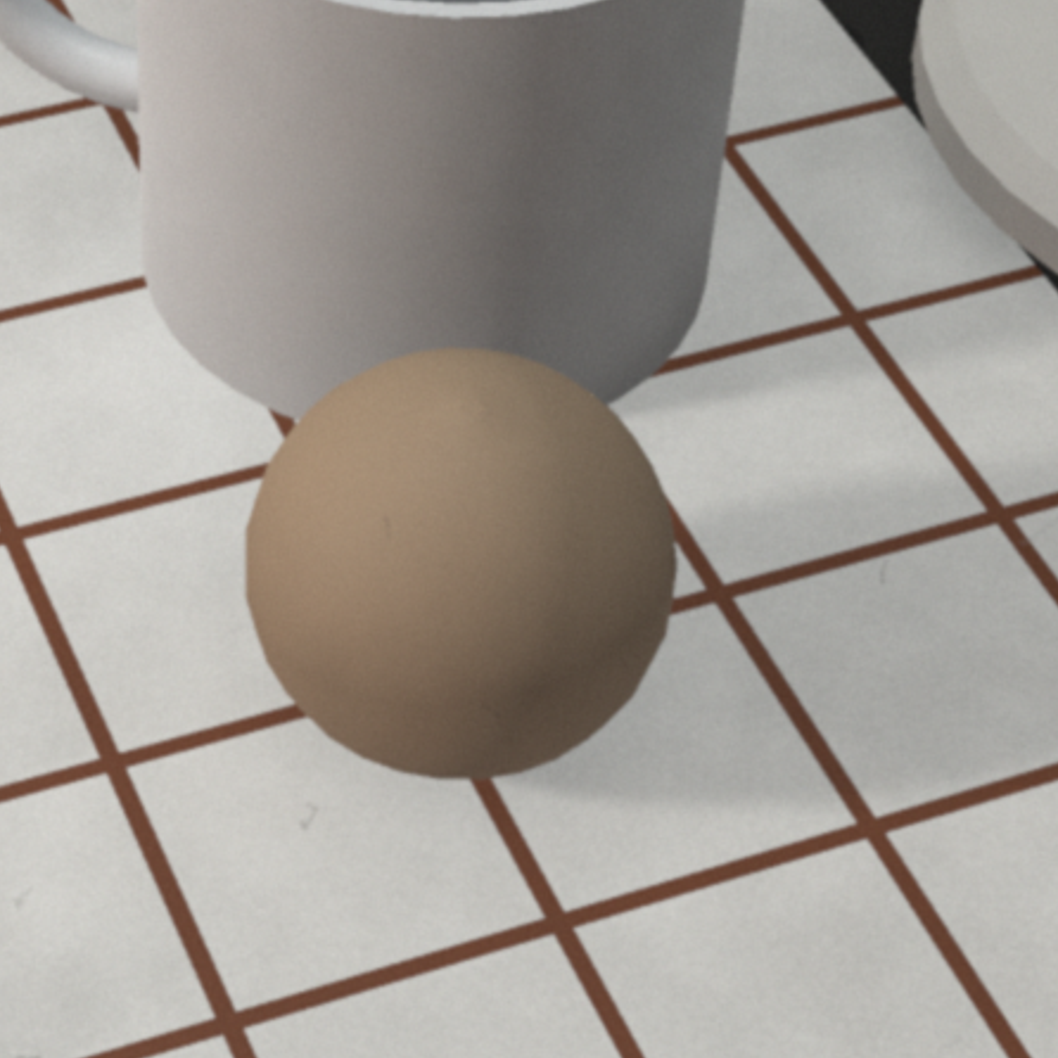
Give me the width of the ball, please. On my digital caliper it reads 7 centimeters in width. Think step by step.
Actual size ~ 7.0 cm (as stated)
There's nothing to calculate: the width is 7.0 cm.
